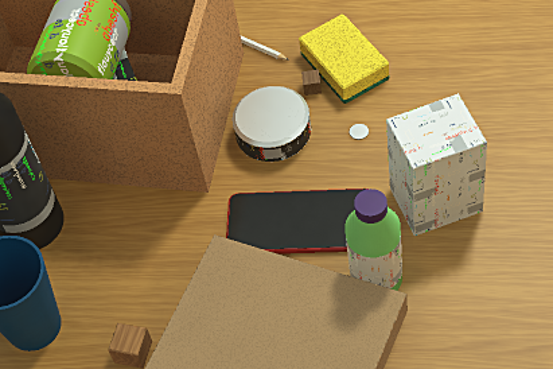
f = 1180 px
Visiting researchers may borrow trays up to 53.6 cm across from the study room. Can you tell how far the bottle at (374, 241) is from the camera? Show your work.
True size ≈ 5.0 cm
Endpoints: (347, 241), (400, 238)
Size in the image = √((400 - 347)² + (241 - 238)²) = 53 px
Distance = focal length · true size / size in the image = 1180 · 5.0 / 53 = 111.3 cm
